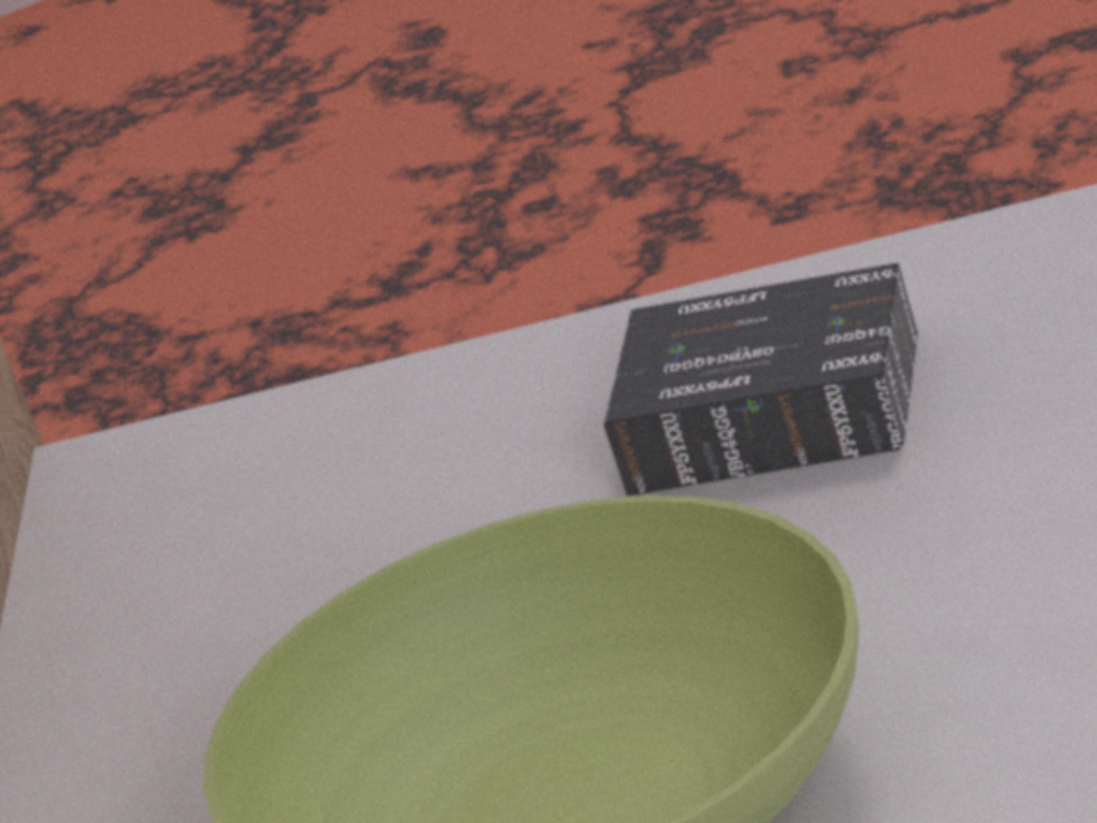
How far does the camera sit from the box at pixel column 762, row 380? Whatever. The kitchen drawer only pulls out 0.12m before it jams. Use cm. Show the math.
Actual size ≈ 9.6 cm
Edges: (608, 406), (915, 353)
Apparent size = √((915 − 608)² + (406 − 353)²) = 312 px
Focal length ≈ 4210 px
Depth = focal length × actual size / apparent size = 4210 × 9.6 / 312 = 129.5 cm
